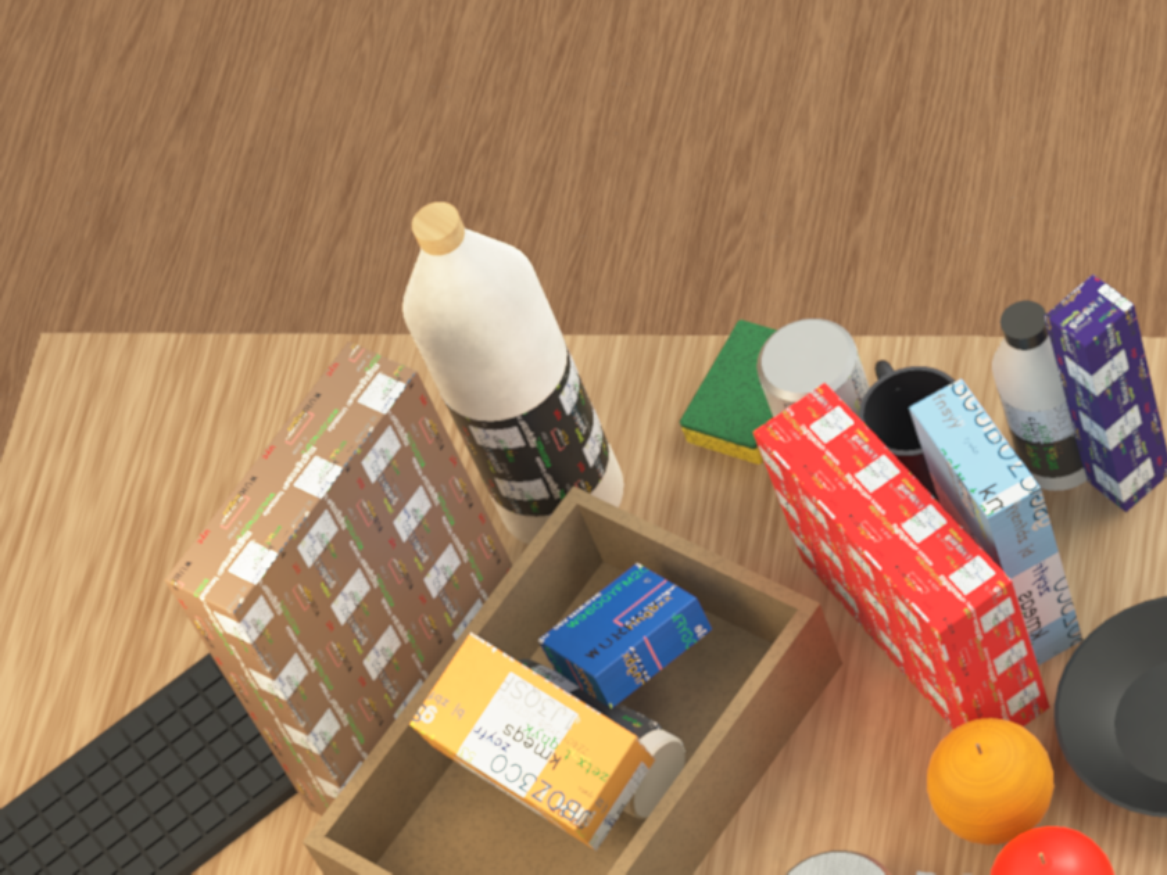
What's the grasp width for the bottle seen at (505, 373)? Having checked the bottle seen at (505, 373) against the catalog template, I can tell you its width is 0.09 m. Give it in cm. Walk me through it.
Actual size ≈ 9.0 cm (from the question)
There's nothing to calculate: the width is 9.0 cm.
